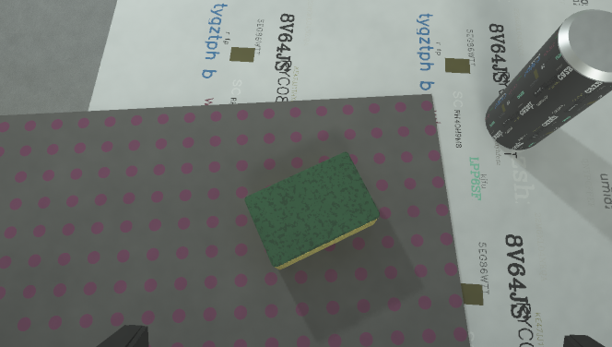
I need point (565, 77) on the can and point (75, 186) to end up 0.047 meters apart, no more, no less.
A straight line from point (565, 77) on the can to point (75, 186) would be 0.396 meters long.
